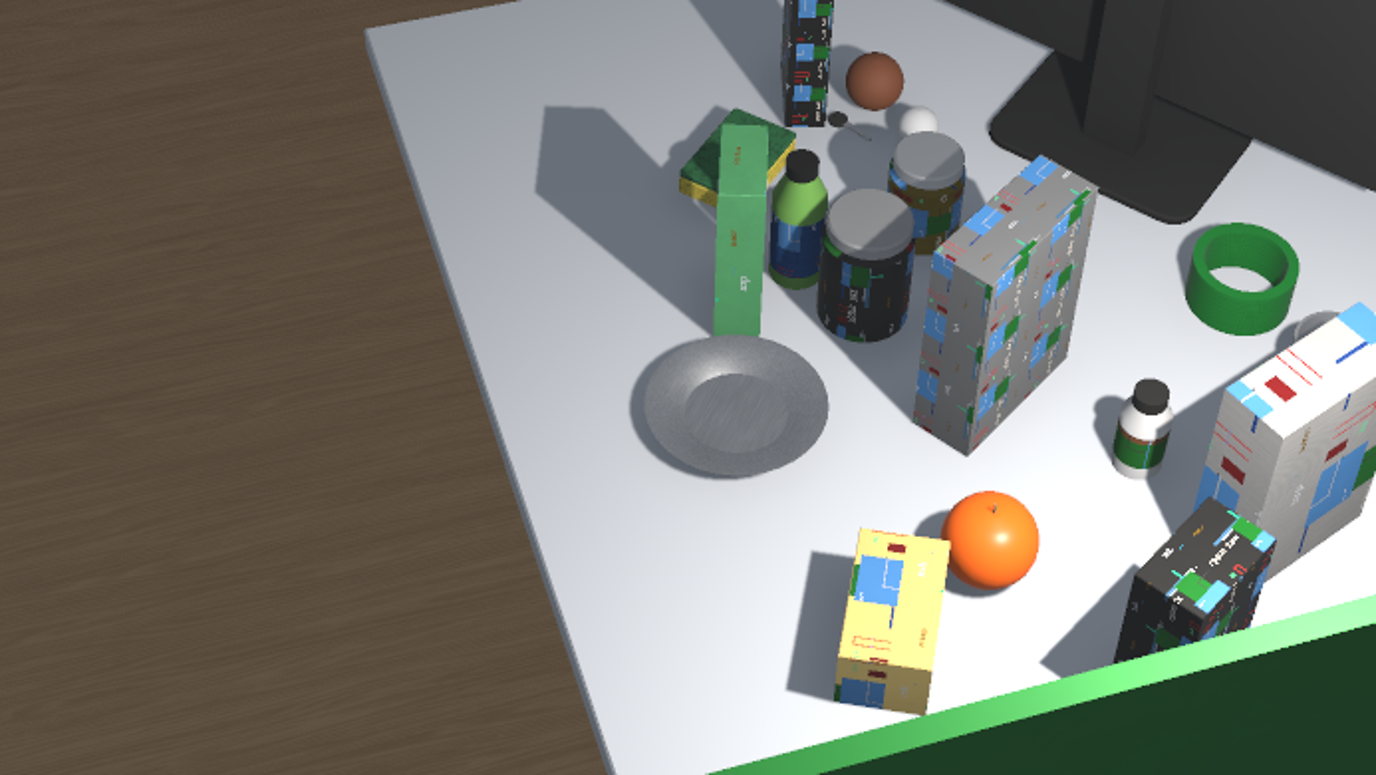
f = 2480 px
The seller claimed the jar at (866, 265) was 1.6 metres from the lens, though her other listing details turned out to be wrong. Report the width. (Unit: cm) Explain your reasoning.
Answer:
Distance from the camera ≈ 215.1 cm
Opposite edges: (821, 262), (912, 269)
Apparent size = √((912 − 821)² + (269 − 262)²) = 91 px
Real size = distance from the camera × apparent size / focal length = 215.1 × 91 / 2480 = 7.9 cm
